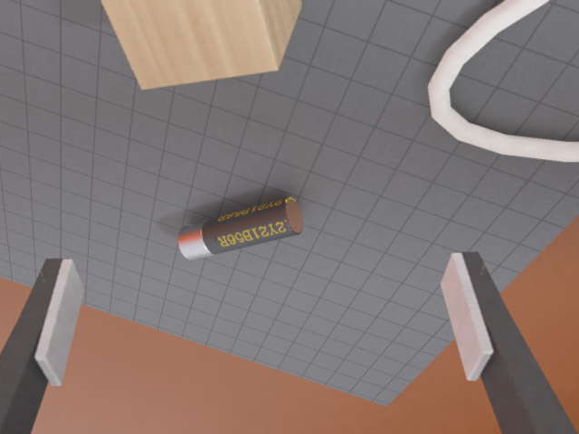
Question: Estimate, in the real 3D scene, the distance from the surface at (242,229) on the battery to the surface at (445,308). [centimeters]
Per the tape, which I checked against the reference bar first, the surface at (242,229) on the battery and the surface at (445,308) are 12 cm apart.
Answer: 12 cm

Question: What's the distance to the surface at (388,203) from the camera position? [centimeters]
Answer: Approx. 26.5 cm

